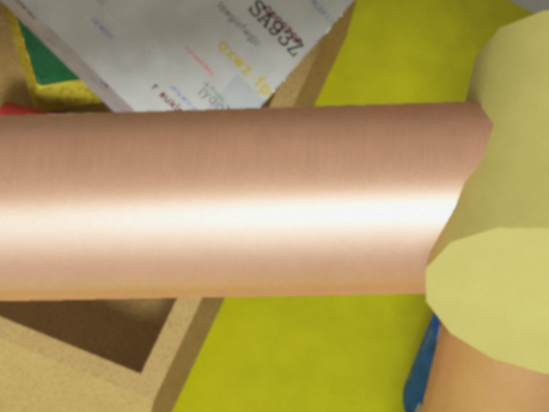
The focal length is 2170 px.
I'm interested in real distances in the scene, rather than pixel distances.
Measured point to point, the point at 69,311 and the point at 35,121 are 524 mm apart.
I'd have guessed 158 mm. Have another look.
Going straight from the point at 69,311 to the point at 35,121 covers 524 mm.
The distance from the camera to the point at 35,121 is 896 mm.
